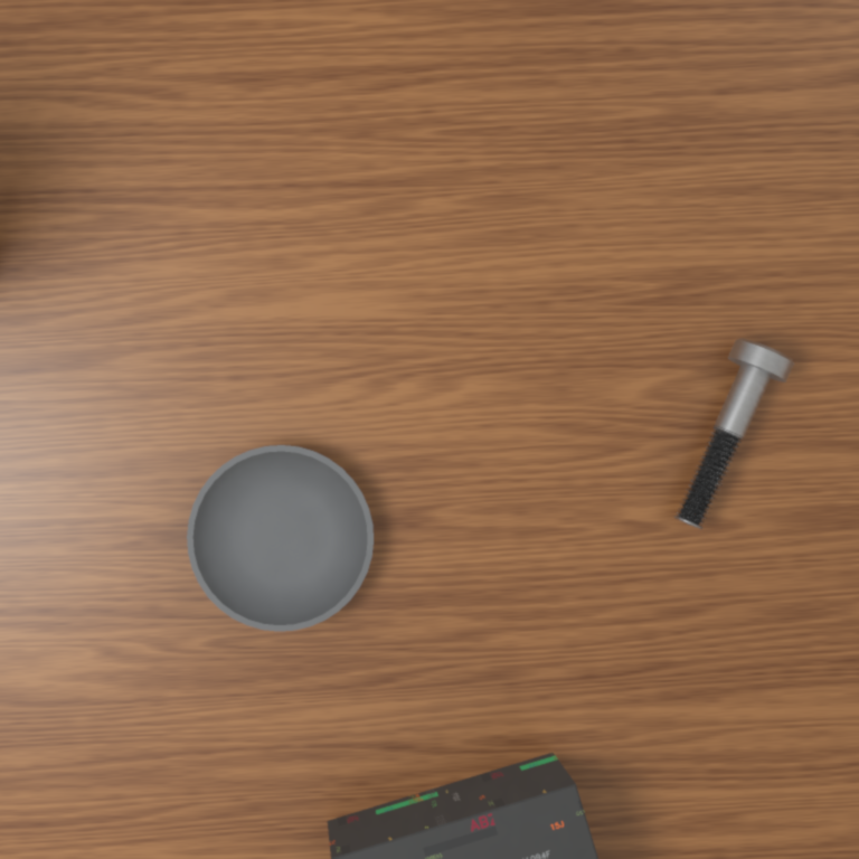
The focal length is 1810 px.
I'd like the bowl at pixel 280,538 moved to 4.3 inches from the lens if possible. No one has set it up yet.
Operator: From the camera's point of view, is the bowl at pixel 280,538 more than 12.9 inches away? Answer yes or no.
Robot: Yes
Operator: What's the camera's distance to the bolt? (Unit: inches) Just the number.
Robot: 34.9
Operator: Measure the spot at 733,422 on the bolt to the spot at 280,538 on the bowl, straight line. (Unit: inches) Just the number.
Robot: 9.1
